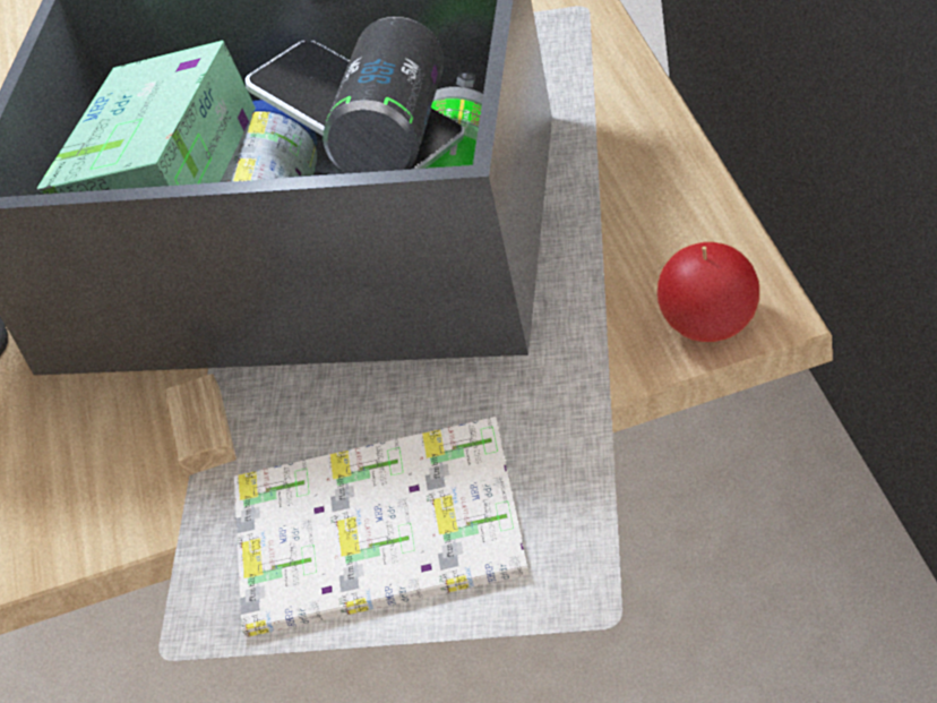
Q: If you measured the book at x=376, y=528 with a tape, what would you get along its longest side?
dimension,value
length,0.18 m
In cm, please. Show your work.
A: True size = 18.0 cm (your figure)
So the length is 18.0 cm.
